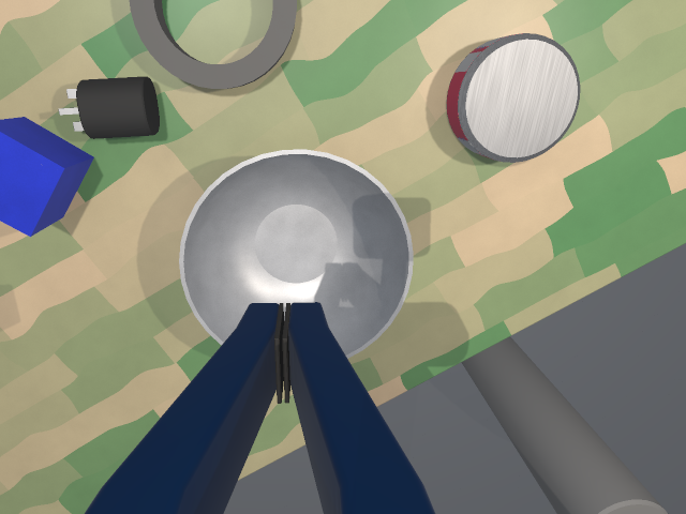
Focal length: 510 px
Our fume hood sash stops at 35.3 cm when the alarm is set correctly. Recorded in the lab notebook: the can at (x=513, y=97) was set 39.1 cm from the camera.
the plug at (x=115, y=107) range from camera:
35.8 cm.
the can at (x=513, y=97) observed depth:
39.1 cm.
